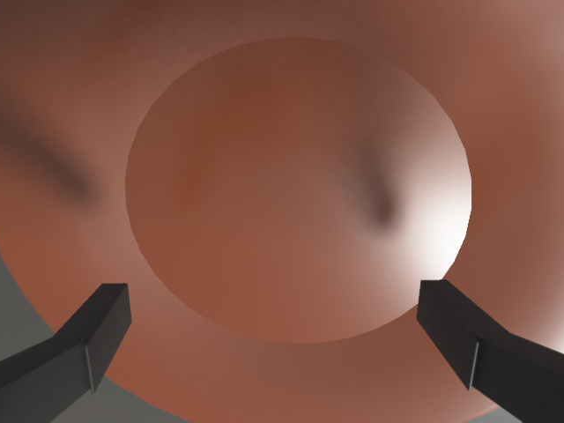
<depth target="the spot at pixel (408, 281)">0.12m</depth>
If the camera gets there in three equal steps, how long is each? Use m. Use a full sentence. That would be 0.04m.
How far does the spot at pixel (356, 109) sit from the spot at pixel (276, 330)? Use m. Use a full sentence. As the crow flies, the spot at pixel (276, 330) to the spot at pixel (356, 109) is 0.076m.
